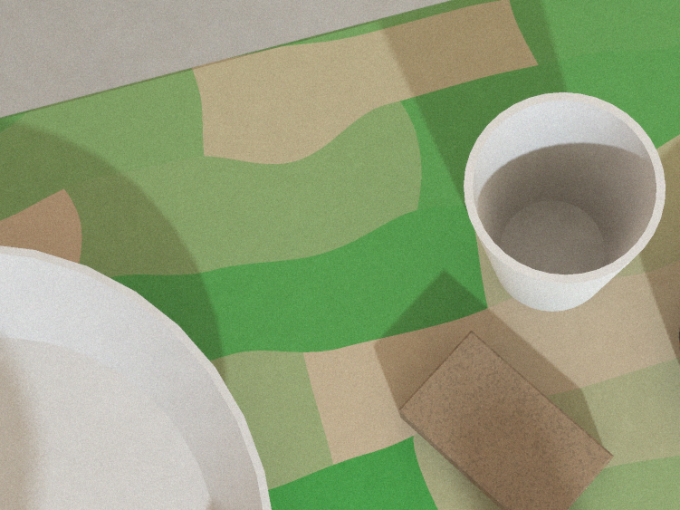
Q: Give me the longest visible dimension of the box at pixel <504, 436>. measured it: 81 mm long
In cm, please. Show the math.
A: Real size = 8.1 cm, as given
Answer: 8.1 cm
